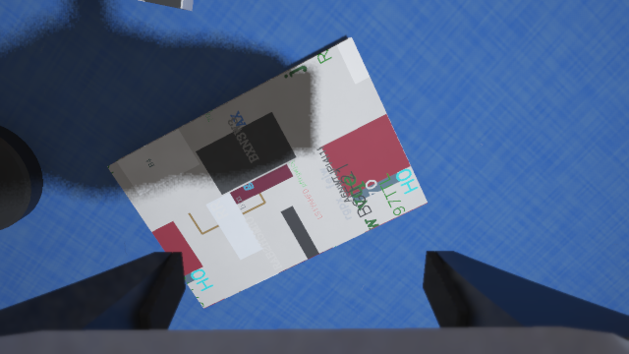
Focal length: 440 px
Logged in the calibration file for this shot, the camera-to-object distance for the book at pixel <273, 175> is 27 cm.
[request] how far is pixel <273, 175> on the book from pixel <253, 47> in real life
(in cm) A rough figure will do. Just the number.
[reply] 8
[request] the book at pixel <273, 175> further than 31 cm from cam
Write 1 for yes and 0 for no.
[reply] 0
